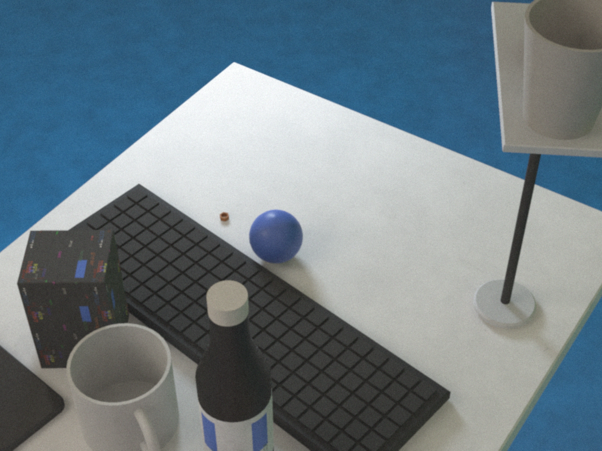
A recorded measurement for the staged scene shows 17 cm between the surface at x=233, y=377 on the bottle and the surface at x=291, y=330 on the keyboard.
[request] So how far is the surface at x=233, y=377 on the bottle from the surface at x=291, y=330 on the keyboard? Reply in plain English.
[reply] Straight-line distance, the surface at x=233, y=377 on the bottle to the surface at x=291, y=330 on the keyboard: 17 cm.
